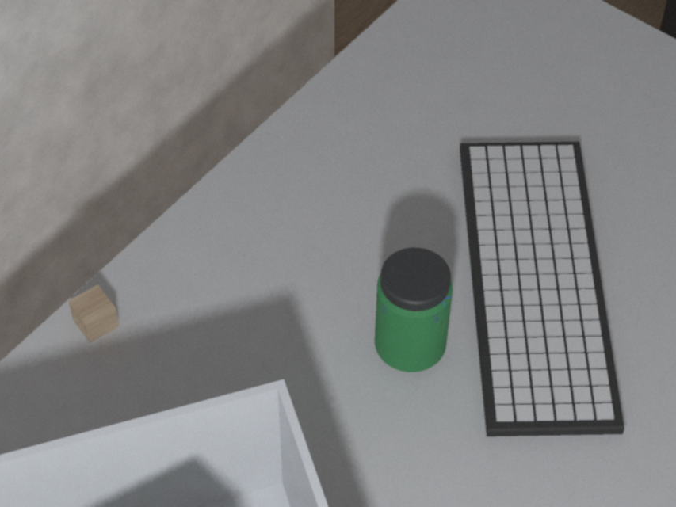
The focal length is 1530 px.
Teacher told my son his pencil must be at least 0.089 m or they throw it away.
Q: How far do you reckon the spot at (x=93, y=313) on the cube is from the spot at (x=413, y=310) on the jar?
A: 0.32 m
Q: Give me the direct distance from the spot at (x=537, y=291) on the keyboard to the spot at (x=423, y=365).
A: 0.15 m
